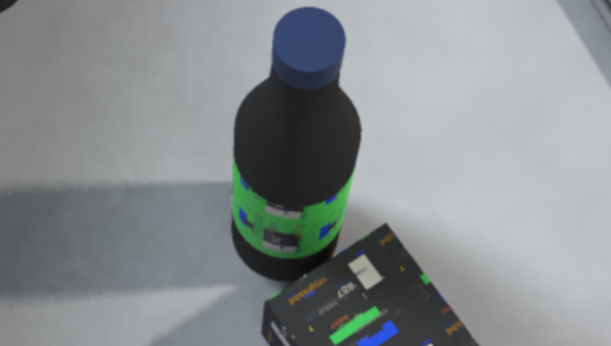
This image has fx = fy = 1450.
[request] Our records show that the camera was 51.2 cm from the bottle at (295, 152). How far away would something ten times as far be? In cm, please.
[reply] 512
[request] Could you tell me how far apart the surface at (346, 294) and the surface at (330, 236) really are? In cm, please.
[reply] 2.9
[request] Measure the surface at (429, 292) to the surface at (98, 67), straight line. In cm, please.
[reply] 19.1
